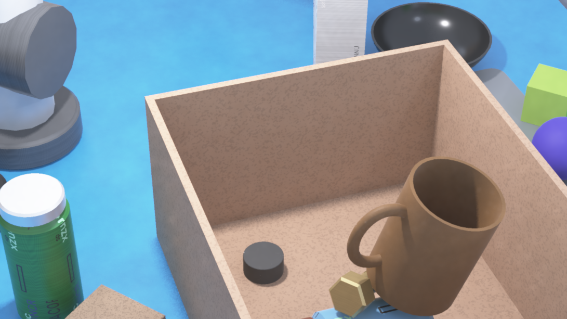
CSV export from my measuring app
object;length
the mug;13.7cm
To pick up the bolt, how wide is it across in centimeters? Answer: About 4cm.
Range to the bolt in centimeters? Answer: About 97.3cm.
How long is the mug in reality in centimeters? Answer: 13.7cm.
